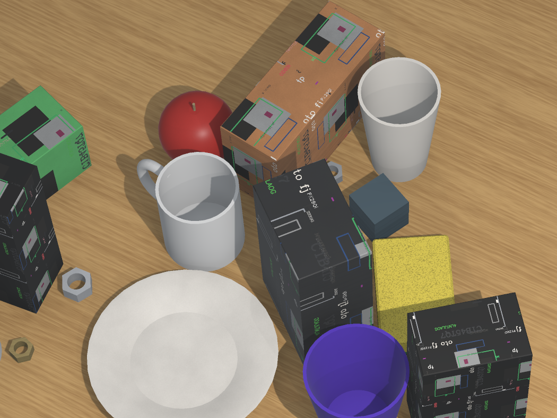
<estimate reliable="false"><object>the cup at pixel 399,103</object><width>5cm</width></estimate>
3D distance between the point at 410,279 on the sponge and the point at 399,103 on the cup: 18cm
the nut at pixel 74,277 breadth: 3cm
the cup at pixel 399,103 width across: 7cm
